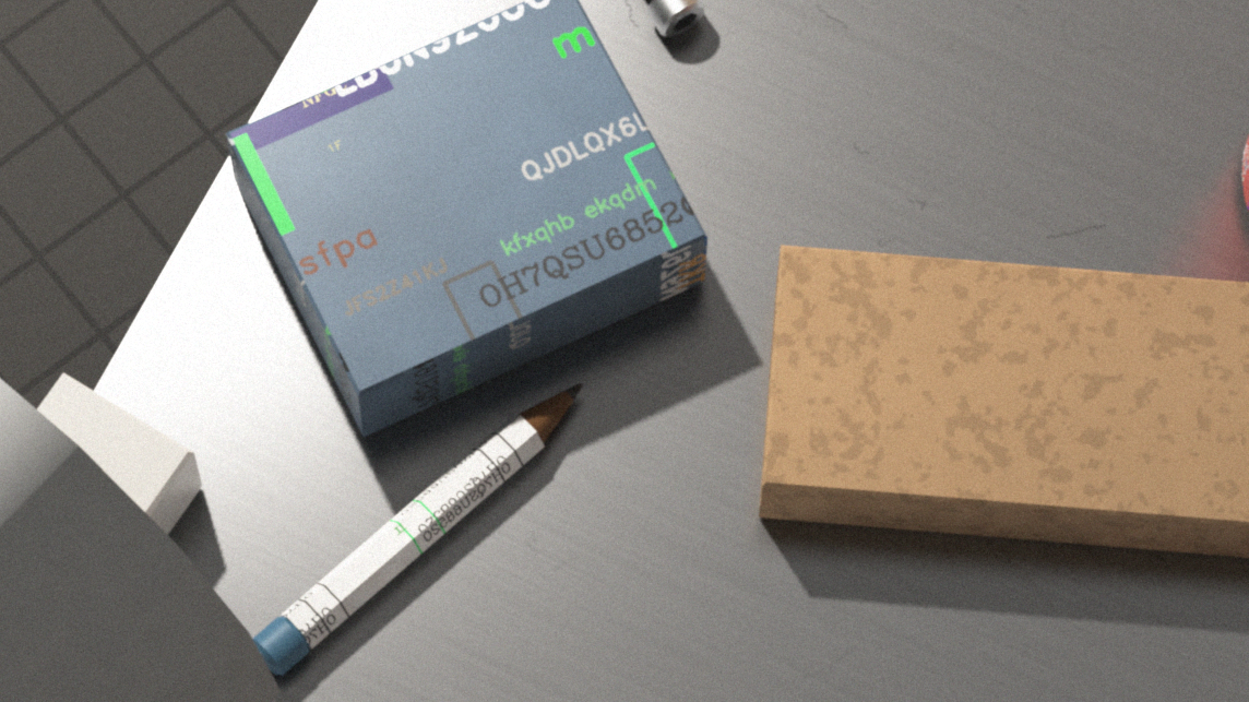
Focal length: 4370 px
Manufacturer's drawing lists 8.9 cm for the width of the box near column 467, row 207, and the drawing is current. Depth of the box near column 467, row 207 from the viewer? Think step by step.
Physical size = 8.9 cm (your figure)
Opposite edges: (288, 288), (646, 124)
Size in pixels = √((646 - 288)² + (288 - 124)²) = 394 px
Depth = focal length × physical size / size in pixels = 4370 × 8.9 / 394 = 98.7 cm
